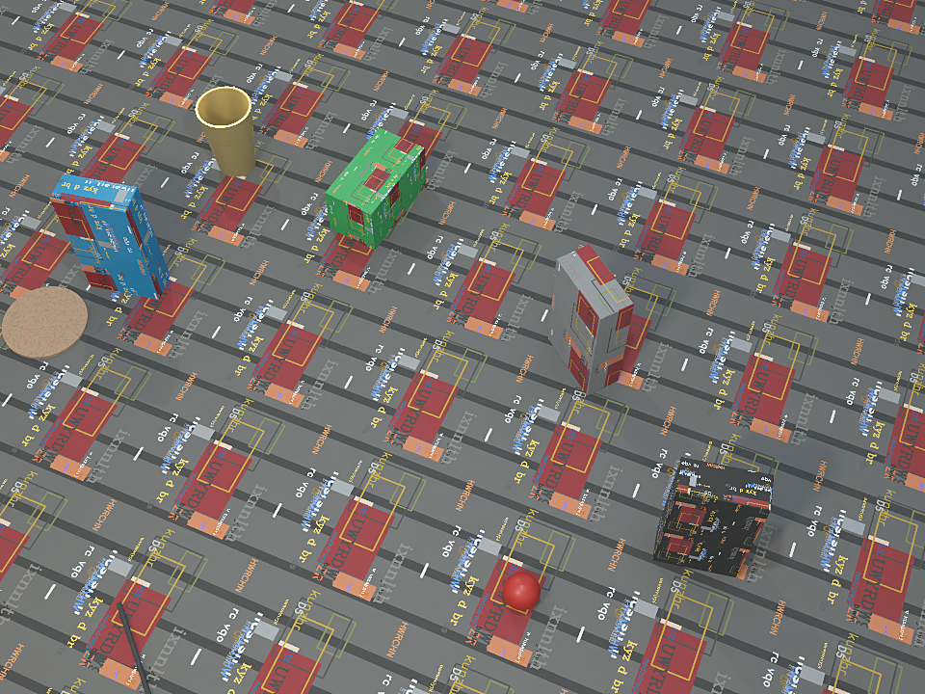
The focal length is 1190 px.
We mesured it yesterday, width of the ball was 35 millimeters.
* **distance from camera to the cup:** 1382 millimeters.
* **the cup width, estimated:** 54 millimeters.
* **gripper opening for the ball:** 35 millimeters.
